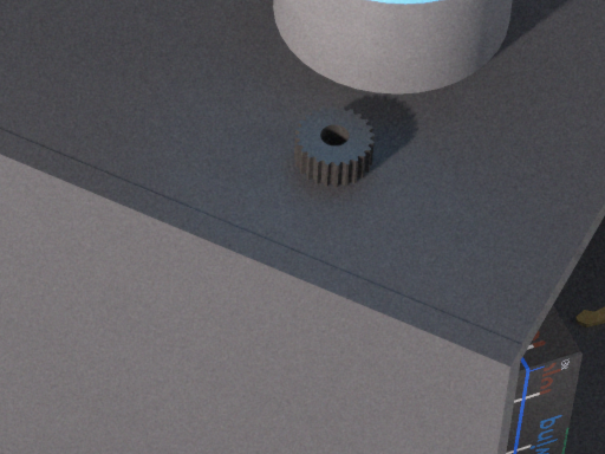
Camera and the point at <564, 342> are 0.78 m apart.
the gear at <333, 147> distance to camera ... 0.61 m.
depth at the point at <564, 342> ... 0.78 m.
